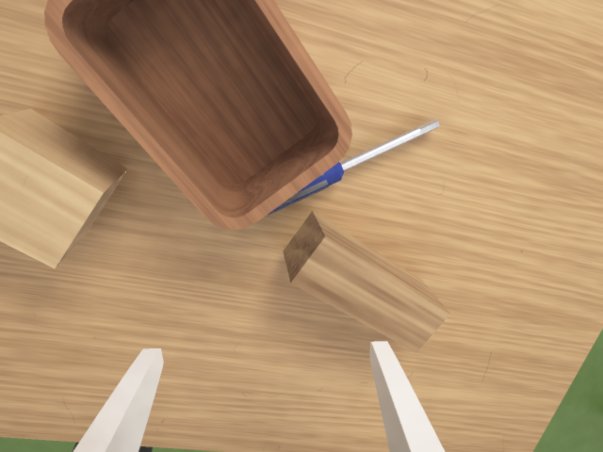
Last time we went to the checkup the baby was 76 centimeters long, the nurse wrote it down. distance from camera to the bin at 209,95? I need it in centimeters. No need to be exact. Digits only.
19
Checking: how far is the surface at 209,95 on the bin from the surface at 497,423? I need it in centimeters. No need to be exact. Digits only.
29
